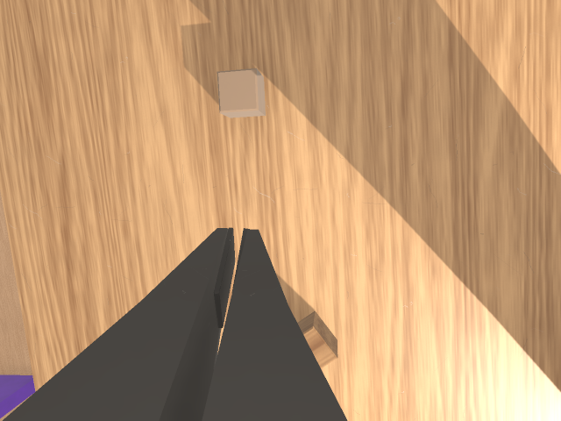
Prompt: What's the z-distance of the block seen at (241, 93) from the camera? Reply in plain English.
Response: Its depth is about 25.9 centimetres.

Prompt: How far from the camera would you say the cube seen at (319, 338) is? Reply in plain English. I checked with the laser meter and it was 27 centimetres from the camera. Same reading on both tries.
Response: Depth: 27 centimetres.

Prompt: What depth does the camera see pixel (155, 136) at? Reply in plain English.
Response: It's 30.2 centimetres away.

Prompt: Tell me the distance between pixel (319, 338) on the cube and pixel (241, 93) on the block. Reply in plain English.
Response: It comes to 19.4 centimetres.

